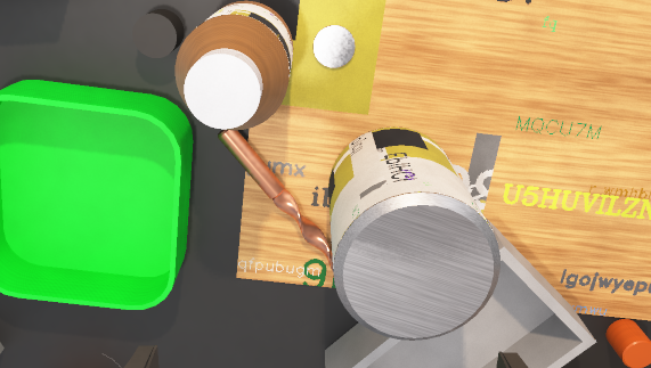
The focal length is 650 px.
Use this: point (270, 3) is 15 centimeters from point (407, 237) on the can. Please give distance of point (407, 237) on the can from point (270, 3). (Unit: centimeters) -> 15 centimetres
